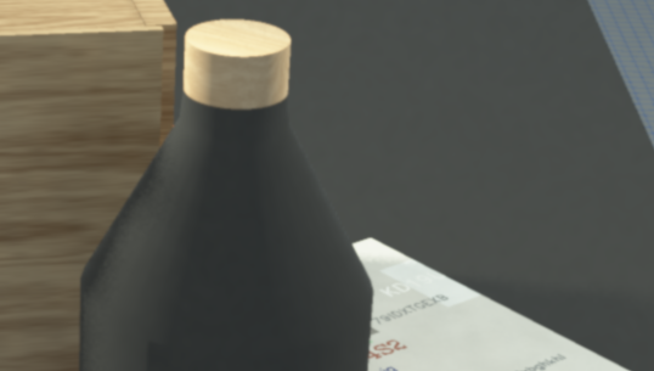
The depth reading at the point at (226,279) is 66 centimeters.
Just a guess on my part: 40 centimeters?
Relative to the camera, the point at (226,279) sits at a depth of 66 centimeters.
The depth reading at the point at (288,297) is 66.4 centimeters.
